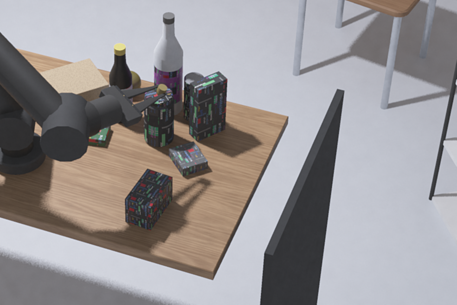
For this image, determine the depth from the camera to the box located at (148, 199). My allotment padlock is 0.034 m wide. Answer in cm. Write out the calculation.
True size ≈ 9.8 cm
Edges: (132, 188), (164, 210)
Size in pixels = √((164 − 132)² + (210 − 188)²) = 39 px
Focal length ≈ 1170 px
Distance = focal length × true size ÷ size in pixels = 1170 × 9.8 ÷ 39 = 294.0 cm
